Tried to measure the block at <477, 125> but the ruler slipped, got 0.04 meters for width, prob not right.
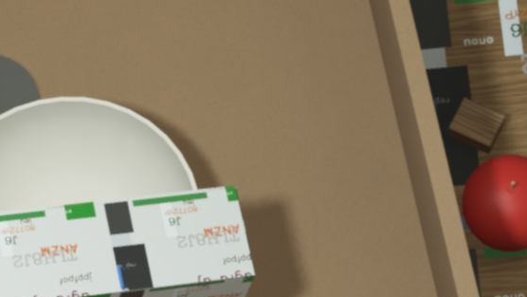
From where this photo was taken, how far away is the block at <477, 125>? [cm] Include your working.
Physical size ≈ 3.5 cm
Edge pixels: (455, 115), (497, 135)
Apparent size = √((497 − 455)² + (135 − 115)²) = 47 px
Focal length ≈ 2590 px
Depth = focal length × physical size / apparent size = 2590 × 3.5 / 47 = 192.9 cm
